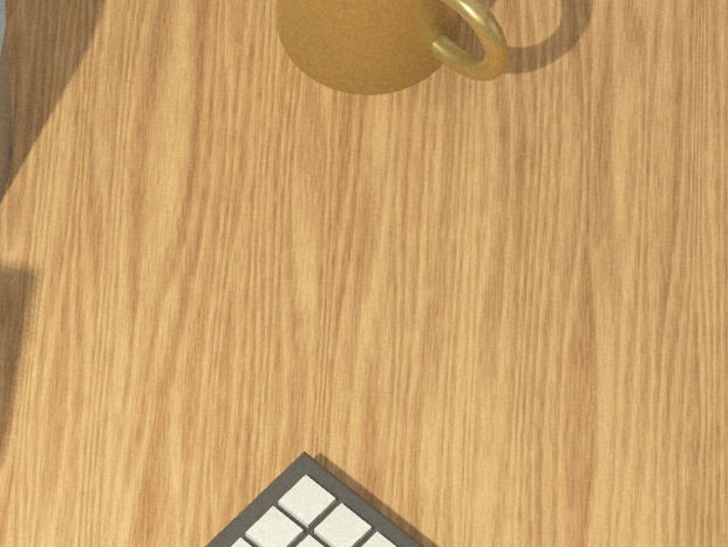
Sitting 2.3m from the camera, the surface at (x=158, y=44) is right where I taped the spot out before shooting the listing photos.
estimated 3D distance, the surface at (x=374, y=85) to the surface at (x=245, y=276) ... 0.1m
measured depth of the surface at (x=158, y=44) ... 2.3m
